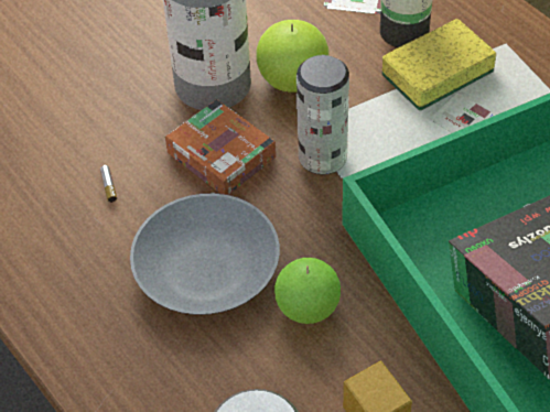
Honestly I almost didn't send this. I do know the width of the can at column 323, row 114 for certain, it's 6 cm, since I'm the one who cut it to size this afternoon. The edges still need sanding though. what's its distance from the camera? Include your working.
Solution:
True span ≈ 6.0 cm (your figure)
Edge pixels: (298, 114), (347, 114)
Span in pixels = 347 - 298 = 49 px
Focal length ≈ 1180 px
Depth = focal length * true span / span in pixels = 1180 * 6.0 / 49 = 144.5 cm
